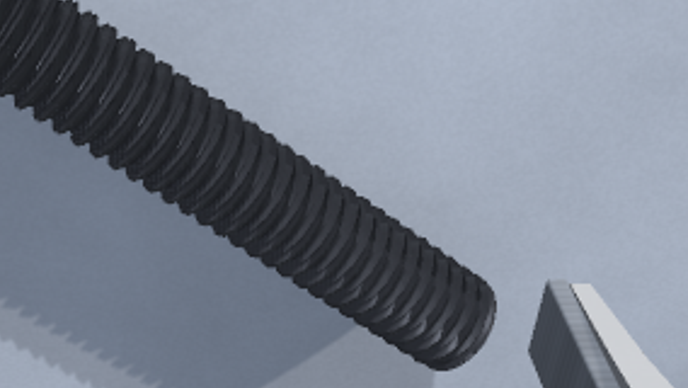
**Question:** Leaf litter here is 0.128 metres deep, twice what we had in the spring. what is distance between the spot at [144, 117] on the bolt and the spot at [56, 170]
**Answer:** 0.03 metres

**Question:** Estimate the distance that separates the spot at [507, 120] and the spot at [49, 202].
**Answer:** 0.069 metres

